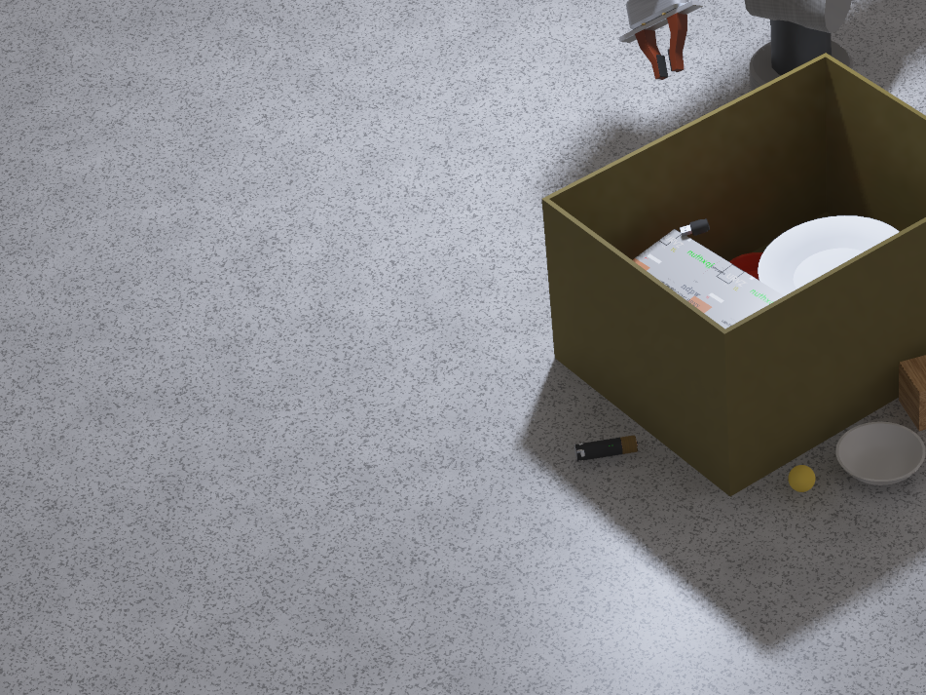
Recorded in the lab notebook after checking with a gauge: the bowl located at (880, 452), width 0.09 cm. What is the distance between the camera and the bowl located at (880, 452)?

3.19 m

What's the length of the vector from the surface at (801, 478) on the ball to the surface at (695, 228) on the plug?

0.32 m

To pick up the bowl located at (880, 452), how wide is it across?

That 0.09 cm doesn't fit this picture. I'd estimate 0.09 m.

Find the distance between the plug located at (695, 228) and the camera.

3.28 m

